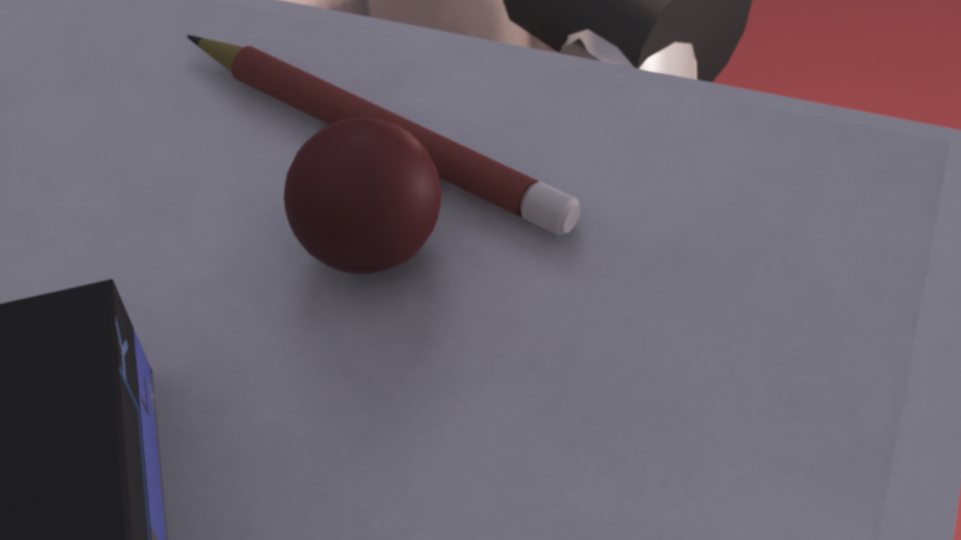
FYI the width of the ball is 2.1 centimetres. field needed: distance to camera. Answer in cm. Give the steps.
Real span = 2.1 cm (from the question)
Opposite edges: (307, 140), (418, 251)
Span in the image = √((418 - 307)² + (251 - 140)²) = 157 px
Focal length ≈ 1420 px
Distance = focal length · real span / span in the image = 1420 · 2.1 / 157 = 19.0 cm
